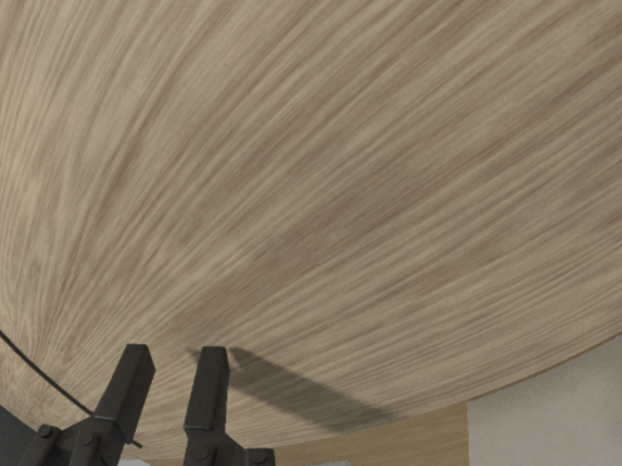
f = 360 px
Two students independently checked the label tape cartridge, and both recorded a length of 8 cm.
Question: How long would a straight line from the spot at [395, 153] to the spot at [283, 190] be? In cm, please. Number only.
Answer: 3

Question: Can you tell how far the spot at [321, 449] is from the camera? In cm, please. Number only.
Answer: 207

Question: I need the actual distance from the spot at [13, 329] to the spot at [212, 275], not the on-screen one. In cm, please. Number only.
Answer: 18

